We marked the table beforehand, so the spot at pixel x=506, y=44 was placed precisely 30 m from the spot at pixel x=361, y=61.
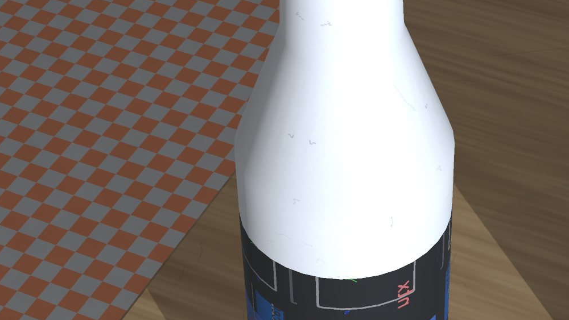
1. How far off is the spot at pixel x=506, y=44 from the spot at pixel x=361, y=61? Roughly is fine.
About 30 centimetres, going by the photo. Is 30 m a typo?
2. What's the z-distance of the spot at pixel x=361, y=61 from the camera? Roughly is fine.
about 41 centimetres
